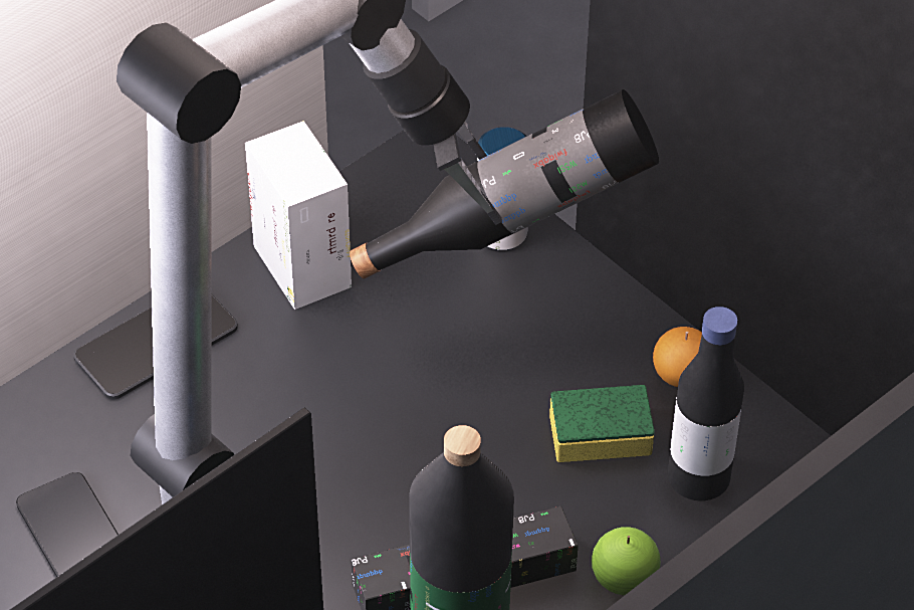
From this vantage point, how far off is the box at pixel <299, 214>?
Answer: 2.42 m
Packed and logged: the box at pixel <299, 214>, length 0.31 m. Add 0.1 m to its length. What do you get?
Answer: 0.41 m
